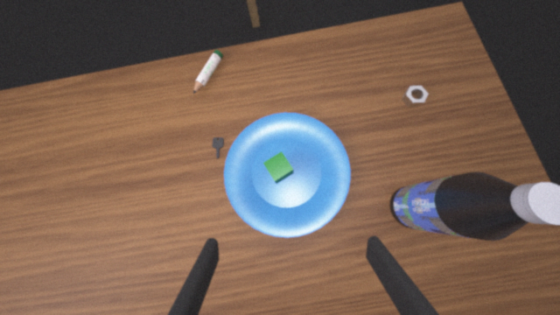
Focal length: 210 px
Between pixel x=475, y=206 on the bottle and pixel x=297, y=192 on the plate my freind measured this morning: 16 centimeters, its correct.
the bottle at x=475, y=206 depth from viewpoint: 14 centimeters
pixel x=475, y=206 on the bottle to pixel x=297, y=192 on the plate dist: 16 centimeters
